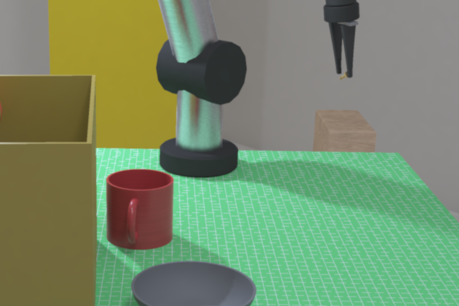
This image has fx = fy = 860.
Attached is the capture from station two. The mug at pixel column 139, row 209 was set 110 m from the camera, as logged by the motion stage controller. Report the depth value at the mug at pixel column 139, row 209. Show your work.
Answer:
110 m can't be right, so I'll go by the picture.
Actual size ~ 8.5 cm
Edge pixels: (106, 209), (172, 209)
Size in pixels = 172 - 106 = 66 px
Distance = focal length * actual size / size in pixels = 860 * 8.5 / 66 = 110.8 cm
